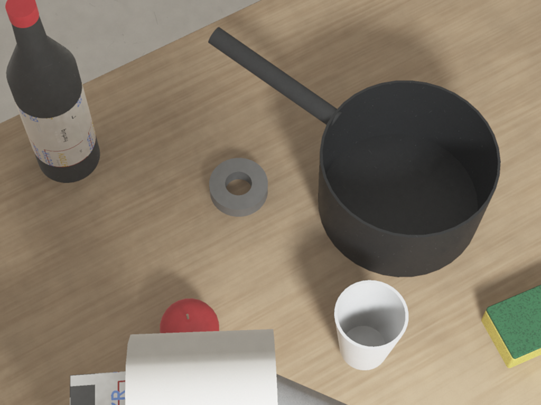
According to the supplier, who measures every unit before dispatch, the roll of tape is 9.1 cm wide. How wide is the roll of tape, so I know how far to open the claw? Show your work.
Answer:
True span: about 9.1 cm (your figure)
There's nothing to calculate: the width is 9.1 cm.
